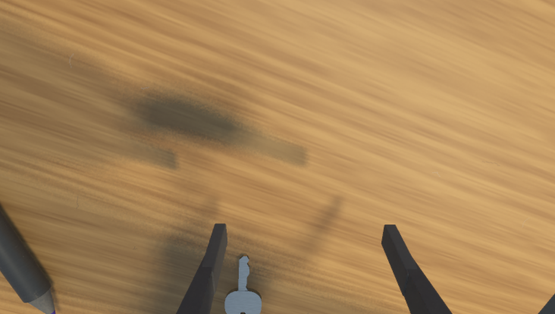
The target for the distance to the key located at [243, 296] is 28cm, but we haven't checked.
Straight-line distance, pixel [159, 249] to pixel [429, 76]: 20.2cm.
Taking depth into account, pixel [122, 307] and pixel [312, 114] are 19.5cm apart.
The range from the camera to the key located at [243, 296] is 22.8cm.
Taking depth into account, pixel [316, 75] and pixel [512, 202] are 15.6cm apart.
